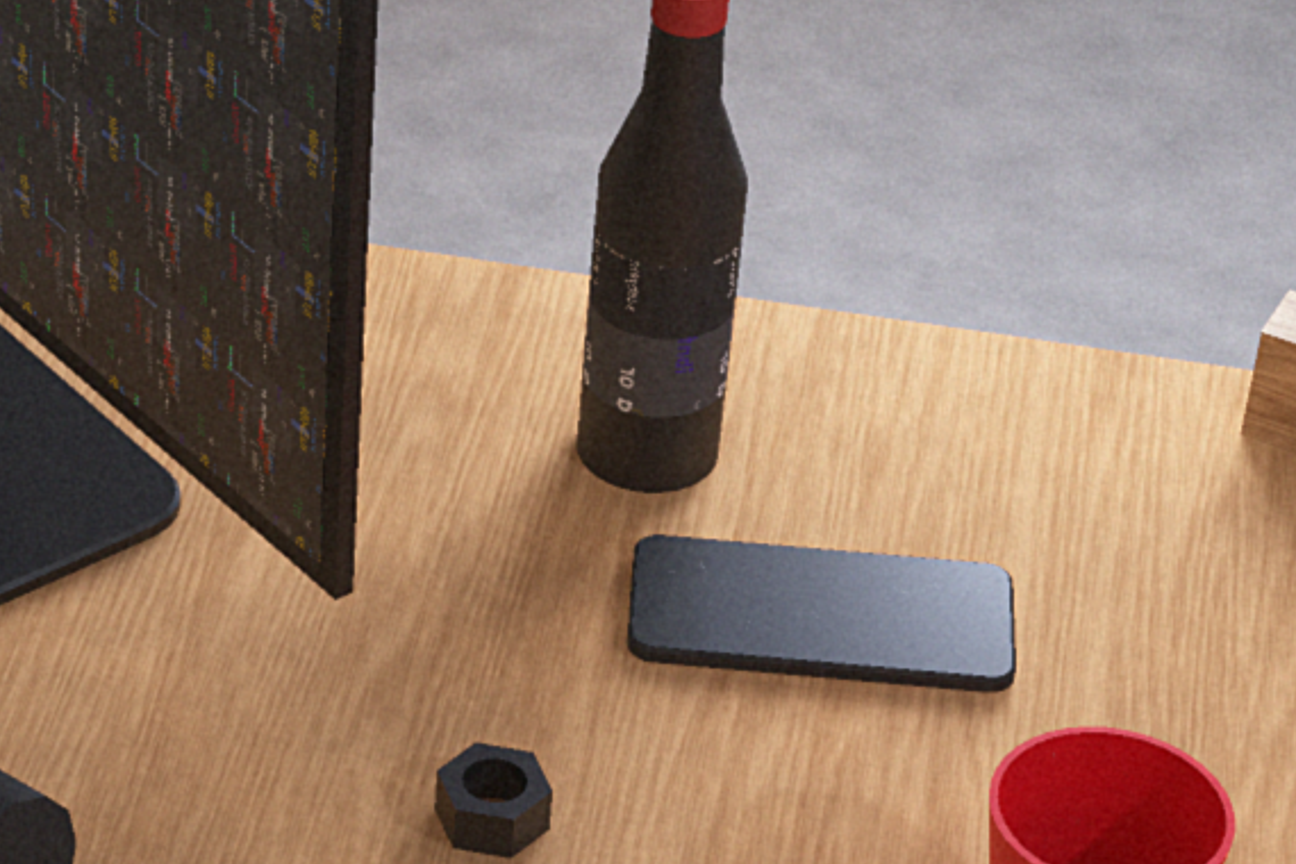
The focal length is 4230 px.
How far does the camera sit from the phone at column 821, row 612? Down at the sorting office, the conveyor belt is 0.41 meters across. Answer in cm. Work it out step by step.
True size ≈ 15.1 cm
Opposite edges: (631, 596), (1012, 630)
Size in pixels = sqrt((1012 - 631)^2 + (630 - 596)^2) = 383 px
Distance from the camera = focal length * true size / size in pixels = 4230 * 15.1 / 383 = 166.8 cm
